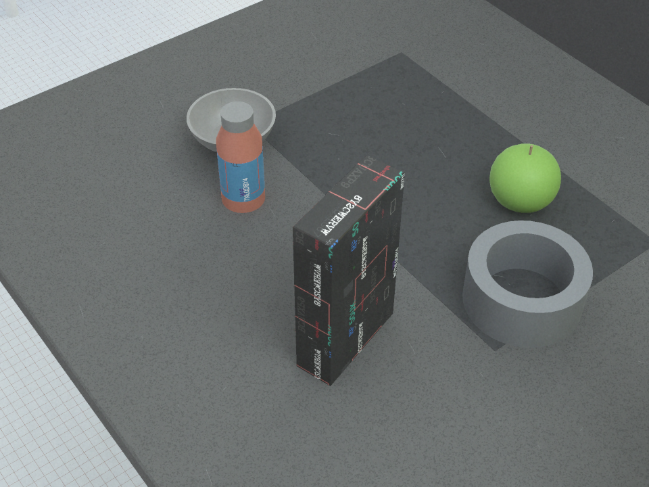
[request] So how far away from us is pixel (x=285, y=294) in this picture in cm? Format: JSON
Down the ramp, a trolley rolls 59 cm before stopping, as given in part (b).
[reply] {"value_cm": 91.2}
